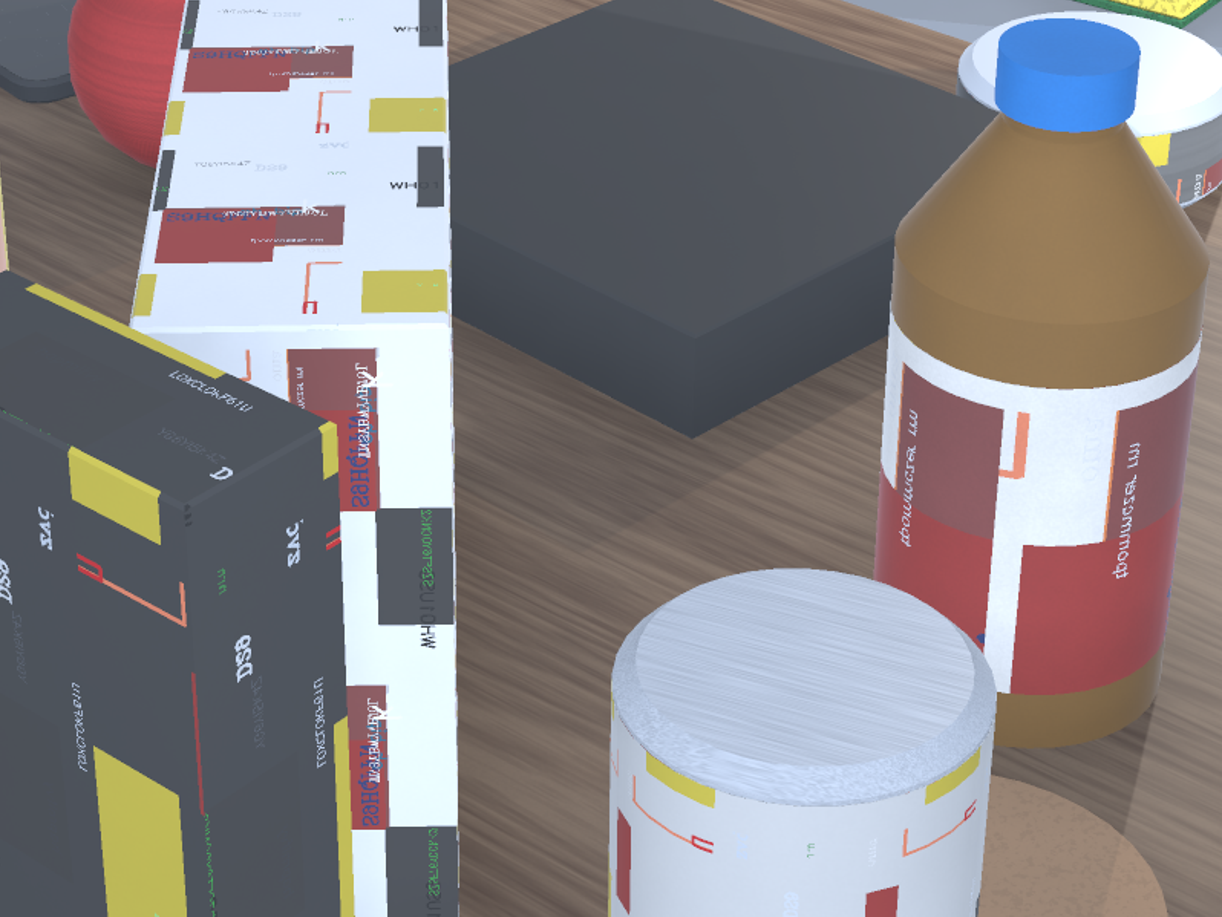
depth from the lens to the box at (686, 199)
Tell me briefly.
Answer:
I'd estimate 88.5 cm.
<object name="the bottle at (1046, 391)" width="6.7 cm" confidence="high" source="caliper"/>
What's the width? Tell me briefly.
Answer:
6.7 cm wide.
